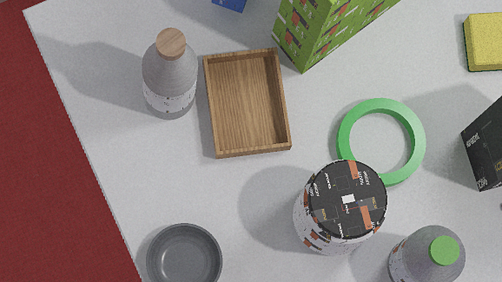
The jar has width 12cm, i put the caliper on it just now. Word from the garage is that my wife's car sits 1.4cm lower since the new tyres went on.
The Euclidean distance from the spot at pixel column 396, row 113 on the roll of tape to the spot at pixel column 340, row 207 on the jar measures 26cm.
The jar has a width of 12cm.
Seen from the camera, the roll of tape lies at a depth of 207cm.
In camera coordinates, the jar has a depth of 186cm.
